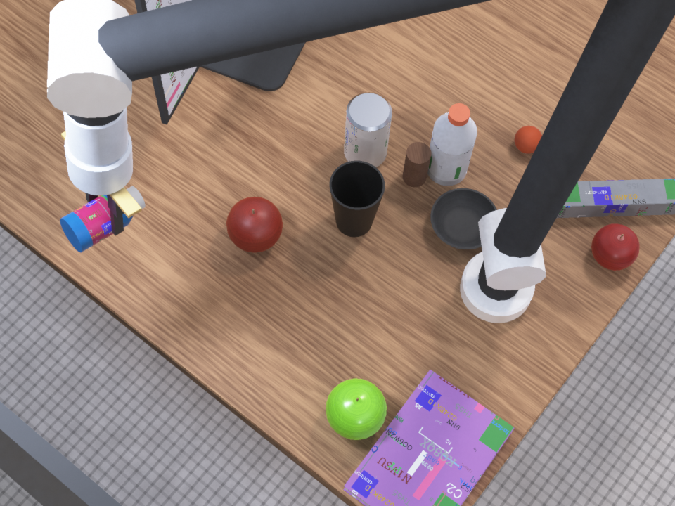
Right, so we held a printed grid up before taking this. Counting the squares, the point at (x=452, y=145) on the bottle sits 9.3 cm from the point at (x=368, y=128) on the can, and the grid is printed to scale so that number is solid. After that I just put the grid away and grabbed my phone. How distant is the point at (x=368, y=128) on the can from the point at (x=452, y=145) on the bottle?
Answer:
9.3 cm
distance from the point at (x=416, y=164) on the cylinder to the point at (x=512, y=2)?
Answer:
29.9 cm
